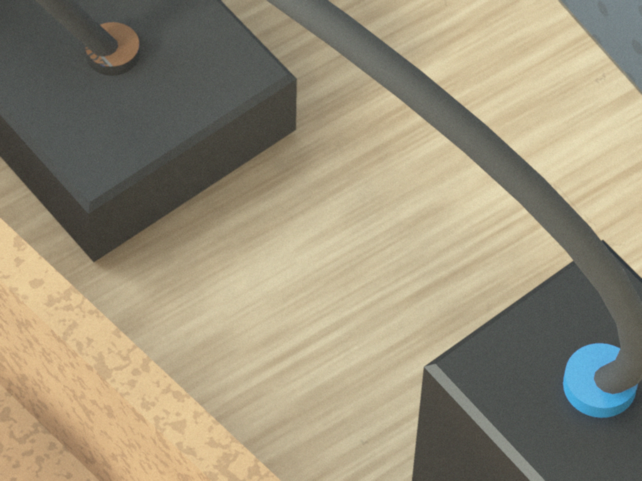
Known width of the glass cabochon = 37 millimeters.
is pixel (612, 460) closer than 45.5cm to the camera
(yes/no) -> no
